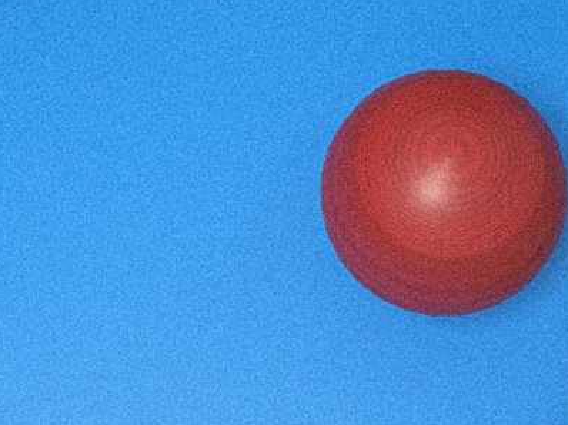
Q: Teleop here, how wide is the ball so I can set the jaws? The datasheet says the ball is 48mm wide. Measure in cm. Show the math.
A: Actual size = 4.8 cm (your figure)
No estimate is needed, so the answer is 4.8 cm.
